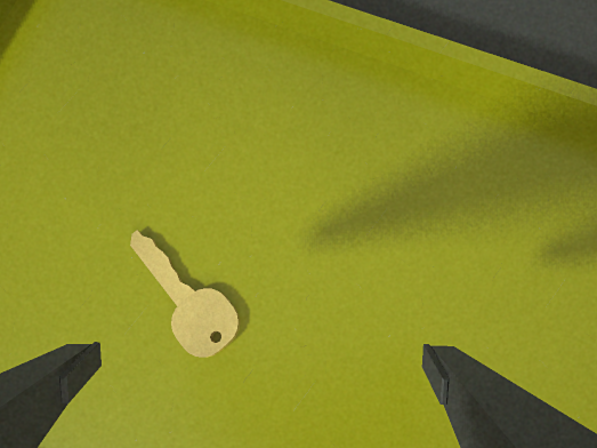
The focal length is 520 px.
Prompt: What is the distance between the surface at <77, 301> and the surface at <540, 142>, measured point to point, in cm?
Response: 17.8 cm

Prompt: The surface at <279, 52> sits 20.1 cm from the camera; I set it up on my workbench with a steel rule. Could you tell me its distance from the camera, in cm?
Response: 20.1 cm

